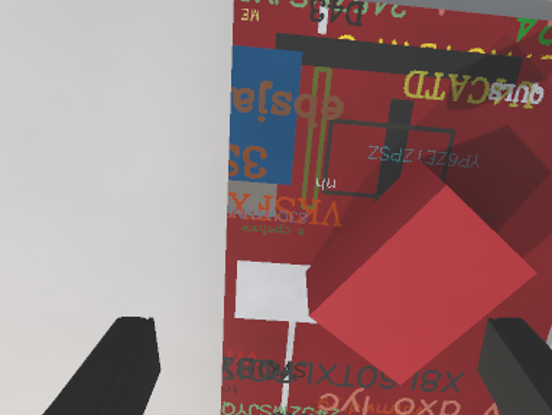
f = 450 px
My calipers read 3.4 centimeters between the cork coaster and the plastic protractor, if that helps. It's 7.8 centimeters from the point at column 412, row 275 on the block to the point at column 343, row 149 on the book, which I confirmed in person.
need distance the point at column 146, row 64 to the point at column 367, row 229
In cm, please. 15.3
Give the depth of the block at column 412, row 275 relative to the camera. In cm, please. 22
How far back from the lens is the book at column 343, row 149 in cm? 24.9
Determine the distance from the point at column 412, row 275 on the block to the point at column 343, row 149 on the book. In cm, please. 7.8
